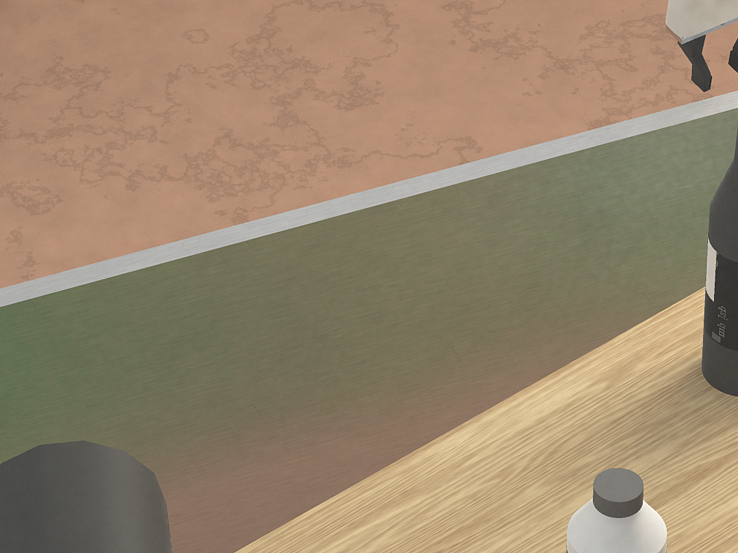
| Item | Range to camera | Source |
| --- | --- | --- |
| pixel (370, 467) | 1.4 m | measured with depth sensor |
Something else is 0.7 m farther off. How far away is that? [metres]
2.1 m.

